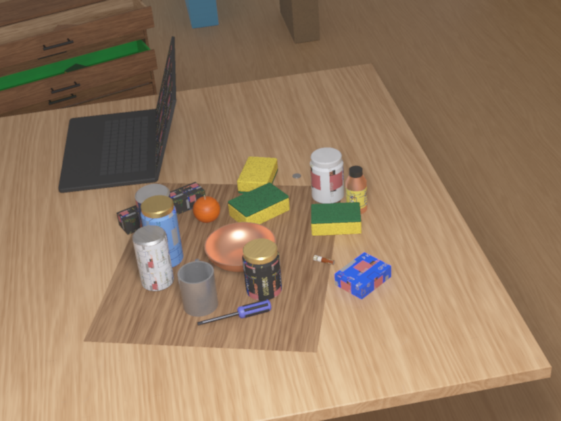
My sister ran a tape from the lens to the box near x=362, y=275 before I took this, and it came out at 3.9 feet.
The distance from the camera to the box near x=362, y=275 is 3.9 feet.
